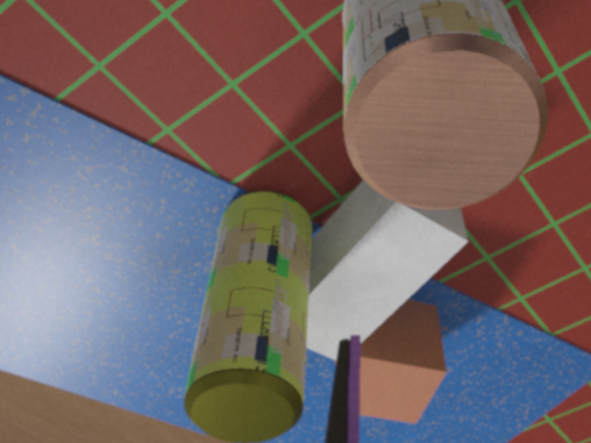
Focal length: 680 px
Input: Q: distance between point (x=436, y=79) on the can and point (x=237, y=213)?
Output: around 18 centimeters
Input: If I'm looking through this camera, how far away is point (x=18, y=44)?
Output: around 34.8 centimeters
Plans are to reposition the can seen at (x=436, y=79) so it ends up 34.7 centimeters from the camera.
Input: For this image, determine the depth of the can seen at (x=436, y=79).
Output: around 22.5 centimeters
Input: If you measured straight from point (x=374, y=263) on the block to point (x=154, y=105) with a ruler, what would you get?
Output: around 14.2 centimeters
